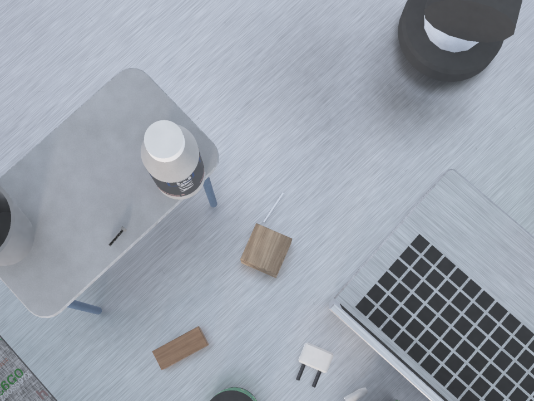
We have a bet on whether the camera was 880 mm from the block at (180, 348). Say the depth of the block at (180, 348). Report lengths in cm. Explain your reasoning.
Real size: about 2.3 cm
Edge pixels: (175, 339), (185, 357)
Size in pixels = sqrt((185 - 175)^2 + (357 - 339)^2) = 21 px
Focal length: about 850 px
Depth = focal length * real size / size in pixels = 850 * 2.3 / 21 = 93.1 cm
